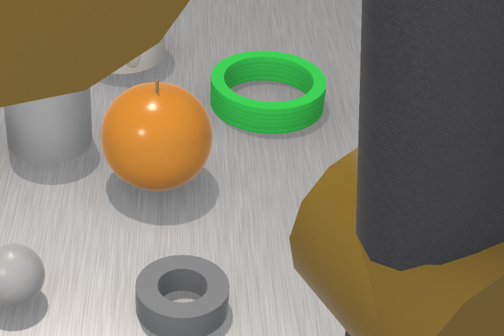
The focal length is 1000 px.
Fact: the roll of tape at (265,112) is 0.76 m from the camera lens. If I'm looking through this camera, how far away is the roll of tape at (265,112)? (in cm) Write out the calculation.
Depth ≈ 76.0 cm (as stated)
No estimate is needed, so the answer is 76.0 cm.
